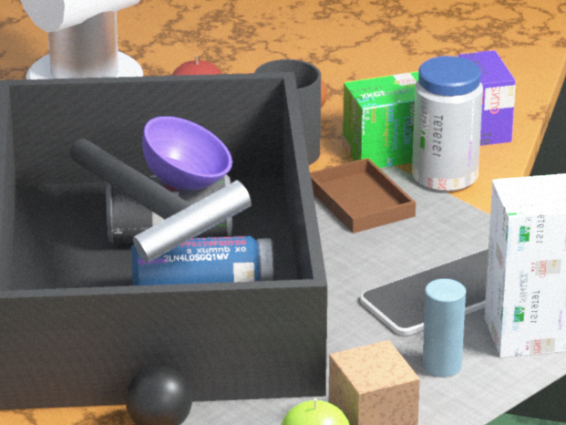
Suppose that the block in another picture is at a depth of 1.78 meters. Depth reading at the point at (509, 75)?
2.53 meters
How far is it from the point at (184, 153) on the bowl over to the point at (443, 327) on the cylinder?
0.36 meters
